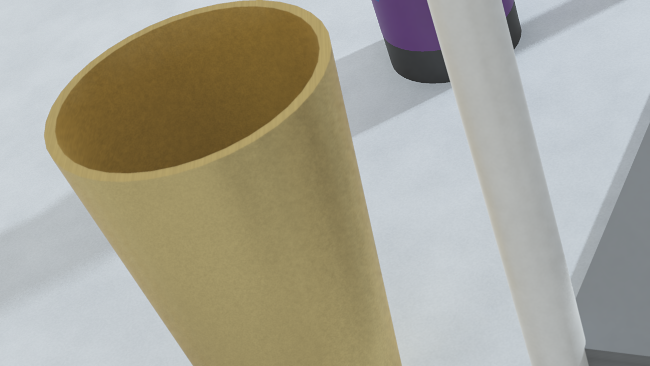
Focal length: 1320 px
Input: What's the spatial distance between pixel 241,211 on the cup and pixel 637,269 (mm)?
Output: Approximately 127 mm
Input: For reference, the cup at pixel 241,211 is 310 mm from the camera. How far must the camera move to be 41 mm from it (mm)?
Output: 269 mm
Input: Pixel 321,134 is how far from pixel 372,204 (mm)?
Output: Approximately 144 mm
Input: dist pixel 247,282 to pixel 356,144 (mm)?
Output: Approximately 172 mm
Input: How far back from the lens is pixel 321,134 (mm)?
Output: Approximately 316 mm
